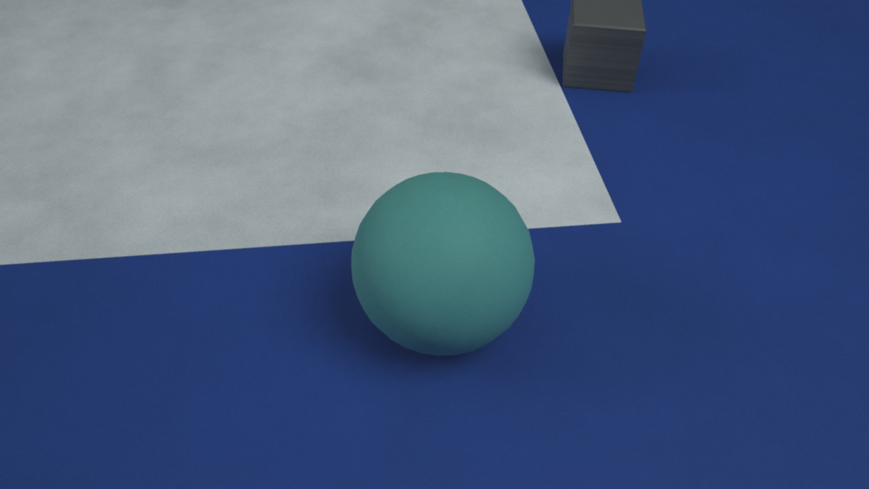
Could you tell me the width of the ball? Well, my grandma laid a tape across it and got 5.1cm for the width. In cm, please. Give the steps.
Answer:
Actual size ≈ 5.1 cm (given)
There's nothing to calculate: the width is 5.1 cm.
